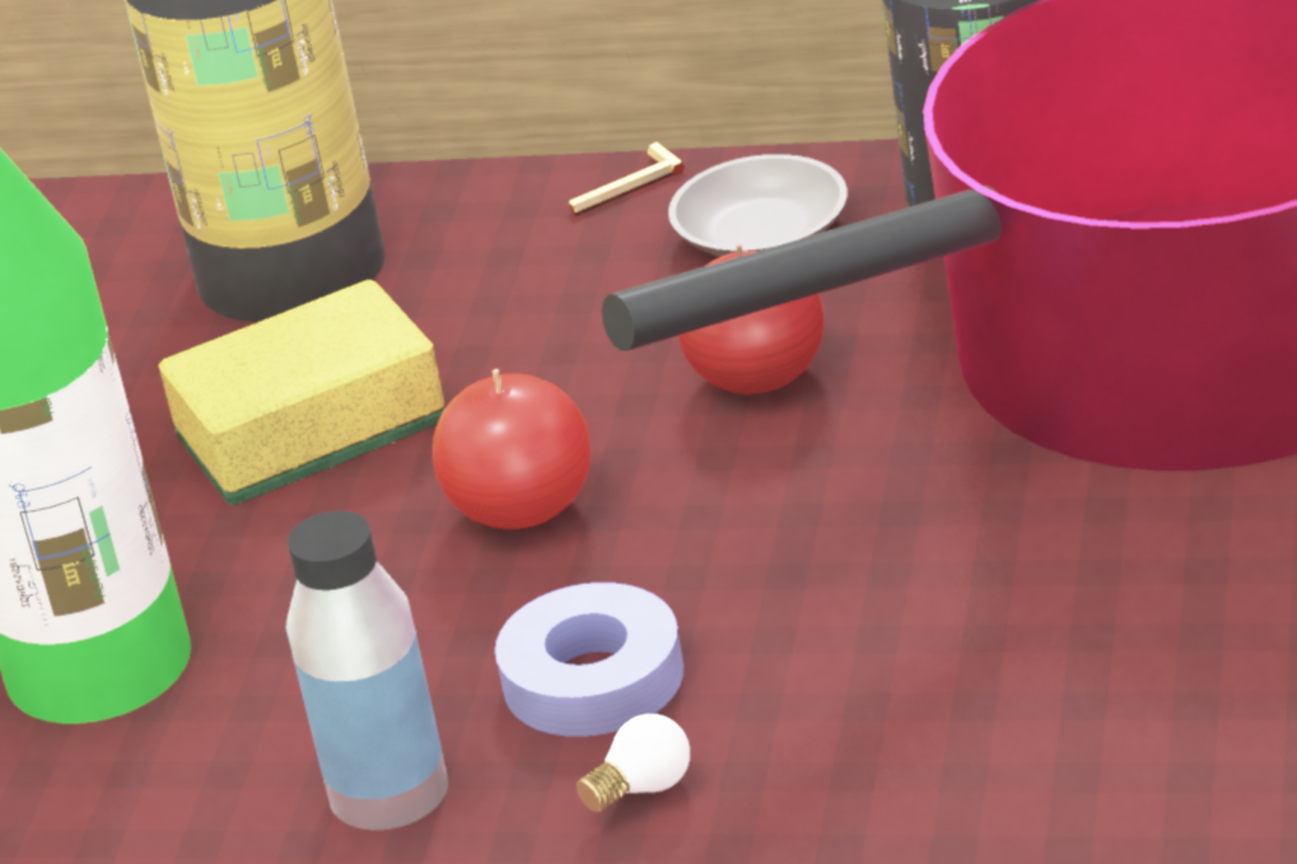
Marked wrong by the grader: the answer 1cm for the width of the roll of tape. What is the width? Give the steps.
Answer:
Distance ~ 141.8 cm
Opposite edges: (502, 677), (678, 641)
Apparent span = sqrt((678 - 502)**2 + (677 - 641)**2) = 180 px
Focal length ~ 3770 px
Real span = distance * apparent span / focal length = 141.8 * 180 / 3770 = 6.8 cm
